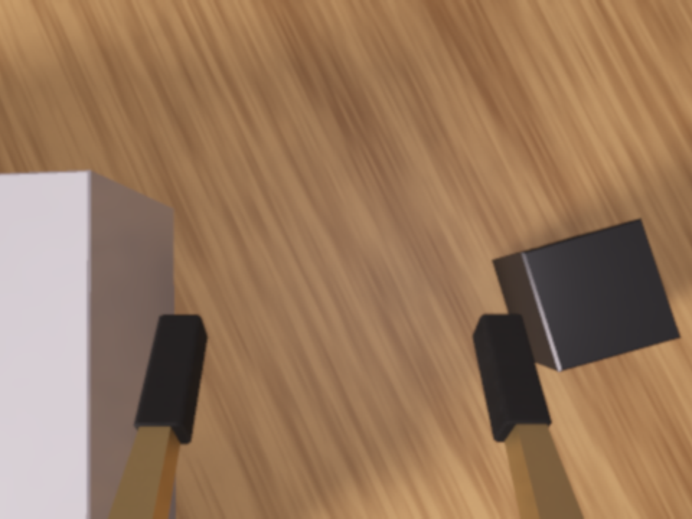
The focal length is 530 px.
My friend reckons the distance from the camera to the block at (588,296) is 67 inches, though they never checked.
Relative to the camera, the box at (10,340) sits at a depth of 6.6 inches.
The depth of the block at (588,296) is 7.8 inches.
